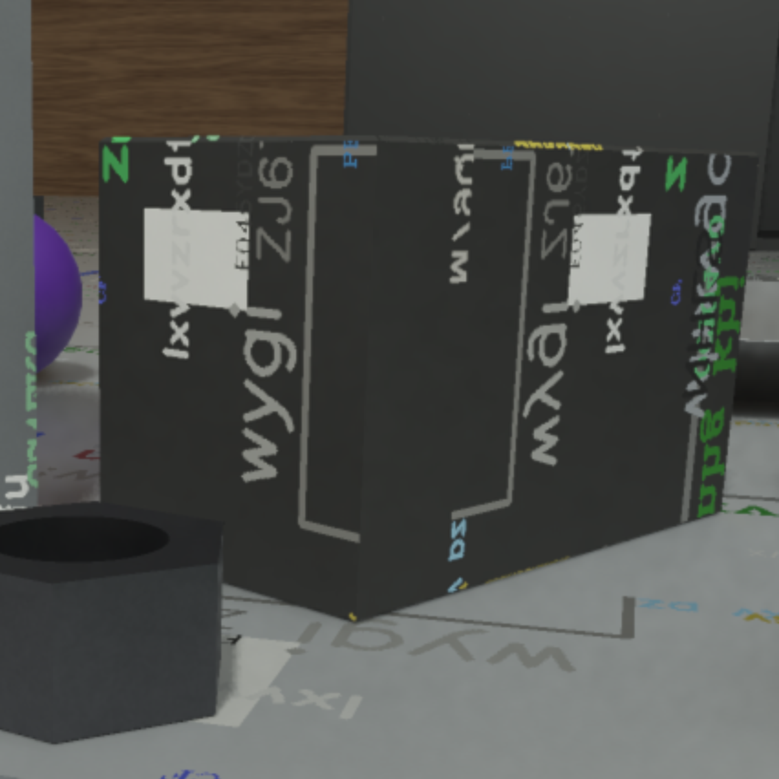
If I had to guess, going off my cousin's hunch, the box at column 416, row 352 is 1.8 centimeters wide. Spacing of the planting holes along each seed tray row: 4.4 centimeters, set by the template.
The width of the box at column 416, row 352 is 7.3 centimeters.
